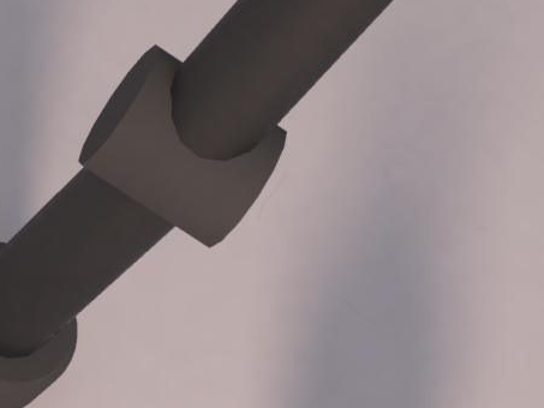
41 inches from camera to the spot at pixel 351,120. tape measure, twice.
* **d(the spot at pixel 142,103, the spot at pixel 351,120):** 11 inches
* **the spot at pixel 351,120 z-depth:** 41 inches
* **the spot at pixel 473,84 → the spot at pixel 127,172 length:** 13 inches
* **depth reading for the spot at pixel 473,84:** 43 inches
